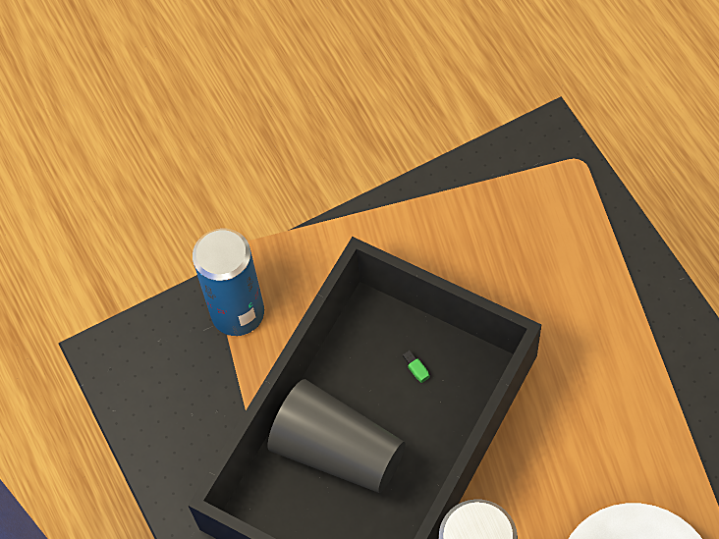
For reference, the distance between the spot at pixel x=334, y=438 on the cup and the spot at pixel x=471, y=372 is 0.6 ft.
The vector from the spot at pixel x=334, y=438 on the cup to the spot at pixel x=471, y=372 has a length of 0.6 ft.
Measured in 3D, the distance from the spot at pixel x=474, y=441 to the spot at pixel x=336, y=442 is 0.4 ft.
